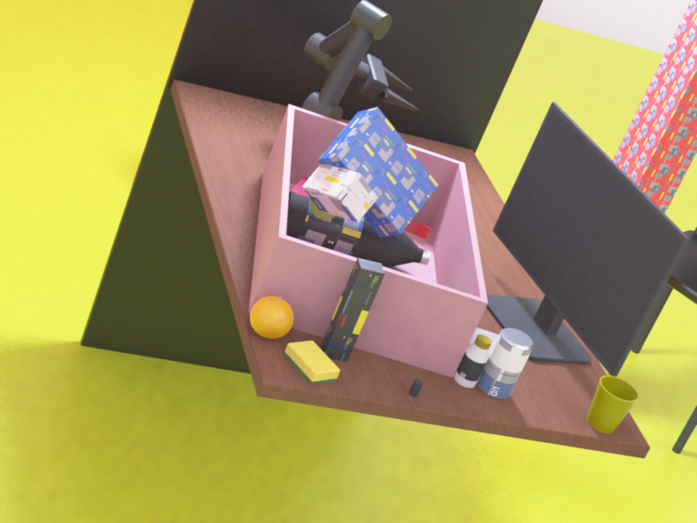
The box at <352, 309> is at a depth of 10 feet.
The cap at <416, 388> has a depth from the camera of 10 feet.
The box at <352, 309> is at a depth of 10 feet.
